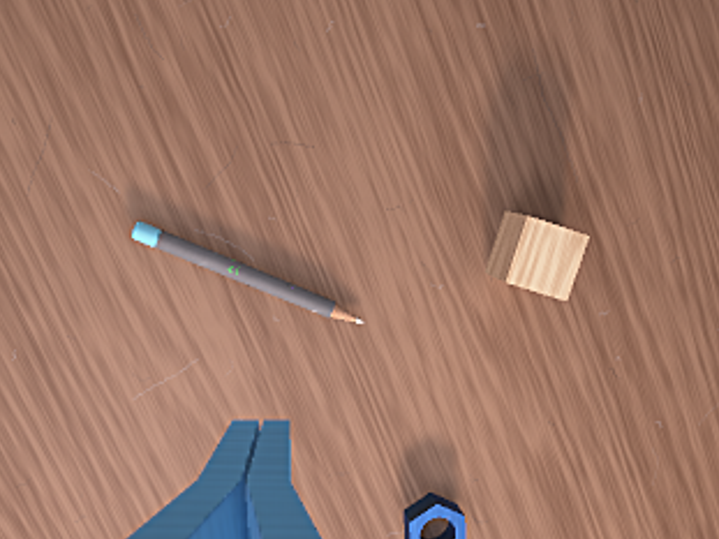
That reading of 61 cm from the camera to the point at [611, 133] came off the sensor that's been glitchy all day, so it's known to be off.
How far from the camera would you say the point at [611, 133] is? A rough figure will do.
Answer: Looks like 45 cm.
